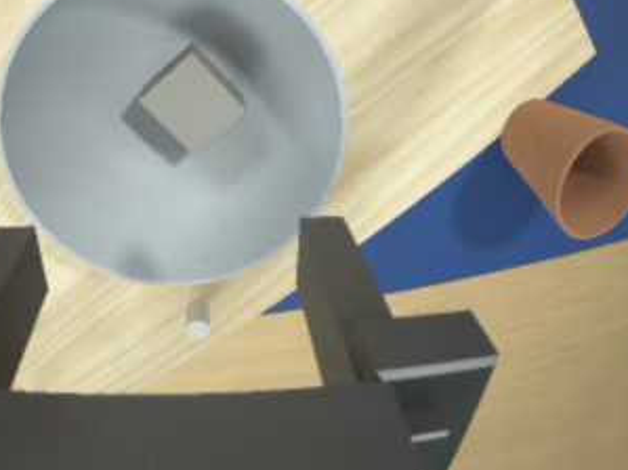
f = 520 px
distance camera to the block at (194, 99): 25 centimetres
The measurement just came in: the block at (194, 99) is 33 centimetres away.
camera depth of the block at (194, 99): 33 centimetres
